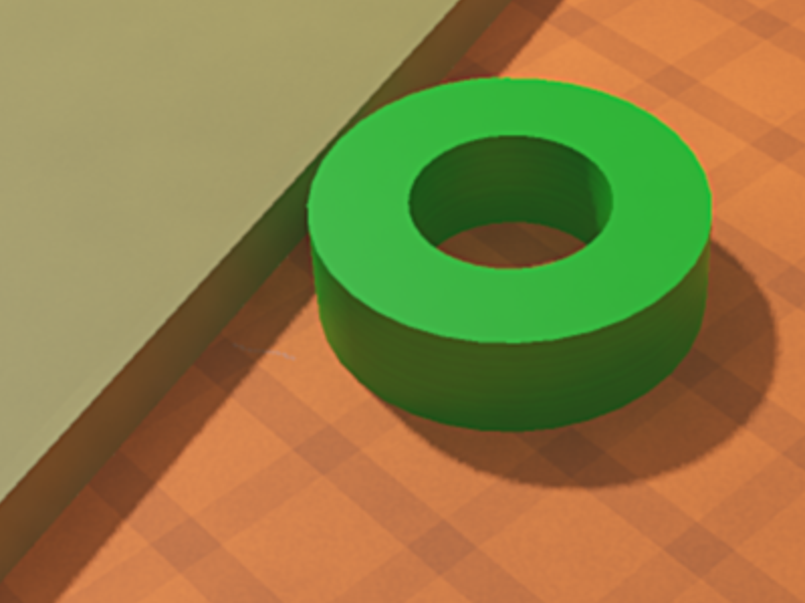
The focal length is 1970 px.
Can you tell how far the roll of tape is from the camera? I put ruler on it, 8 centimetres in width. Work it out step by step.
Actual span = 8.0 cm (your figure)
Edge pixels: (313, 255), (709, 255)
Apparent span = 709 - 313 = 396 px
Depth = focal length * actual span / apparent span = 1970 * 8.0 / 396 = 39.8 cm
